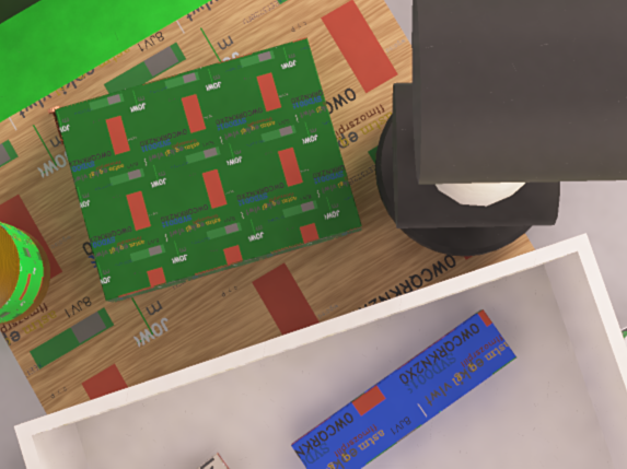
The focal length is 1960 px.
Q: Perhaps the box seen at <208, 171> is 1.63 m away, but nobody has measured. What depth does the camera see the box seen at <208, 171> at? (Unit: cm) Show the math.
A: True span ≈ 19.8 cm
Opposite edges: (81, 206), (334, 134)
Span in the image = √((334 - 81)² + (206 - 134)²) = 263 px
Distance = focal length × true span / span in the image = 1960 × 19.8 / 263 = 147.6 cm
